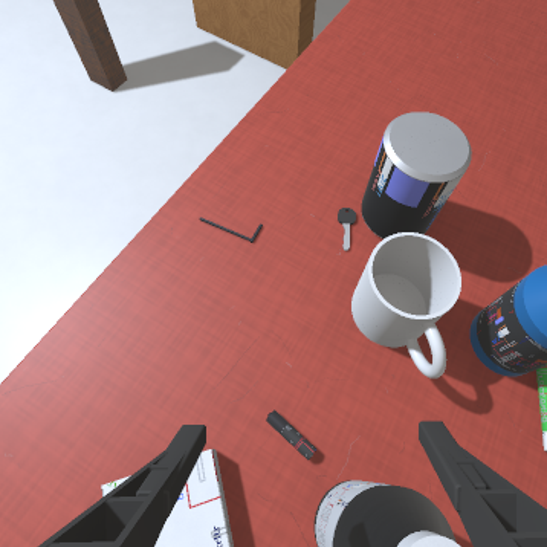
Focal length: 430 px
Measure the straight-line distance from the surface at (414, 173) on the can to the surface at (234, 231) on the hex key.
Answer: 18.2cm.
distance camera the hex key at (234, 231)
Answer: 41.7cm.
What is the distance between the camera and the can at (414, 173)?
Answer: 31.5cm.
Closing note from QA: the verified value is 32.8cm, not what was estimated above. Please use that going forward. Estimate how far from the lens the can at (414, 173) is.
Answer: 32.8cm.
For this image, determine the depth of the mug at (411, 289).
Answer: 40.4cm.
